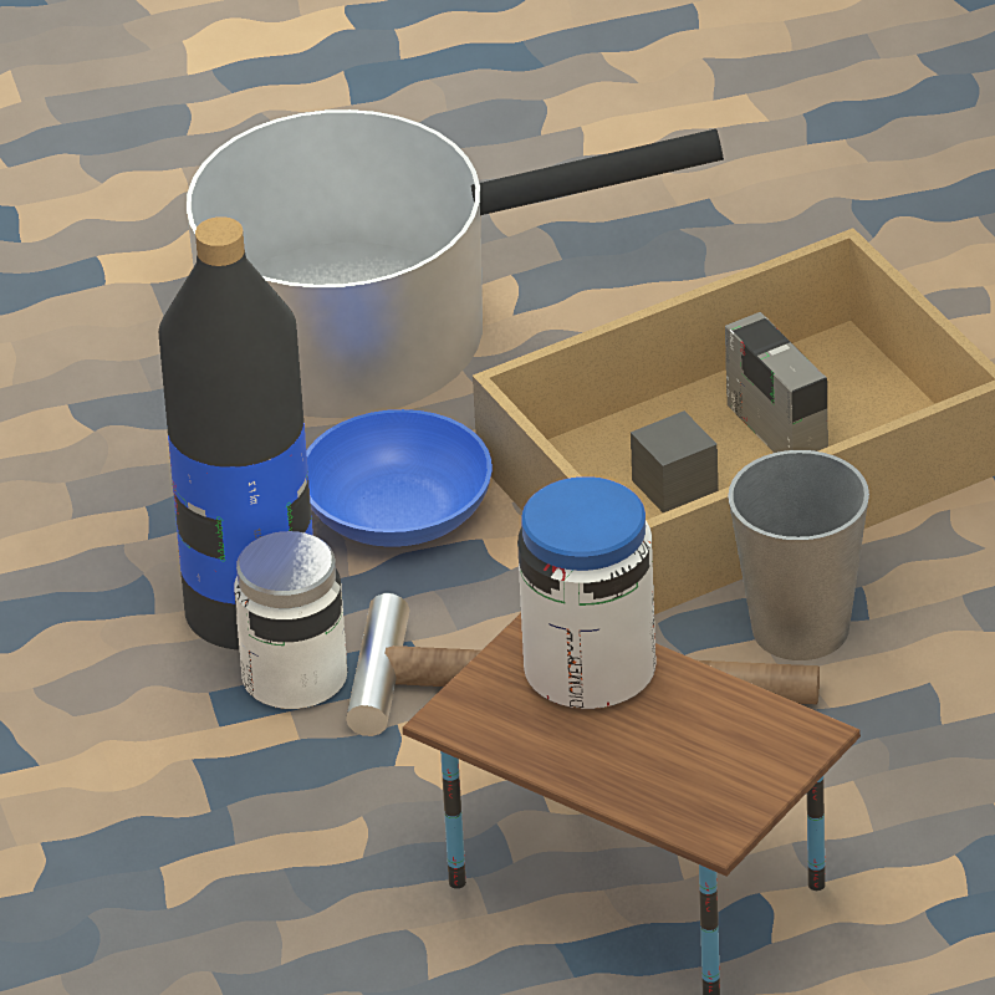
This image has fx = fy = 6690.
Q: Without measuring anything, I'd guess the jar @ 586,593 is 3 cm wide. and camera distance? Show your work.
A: True size ≈ 8.0 cm
Edges: (520, 596), (651, 589)
Size in pixels = √((651 − 520)² + (596 − 589)²) = 131 px
Distance from the camera = focal length × true size / size in pixels = 6690 × 8.0 / 131 = 408.5 cm
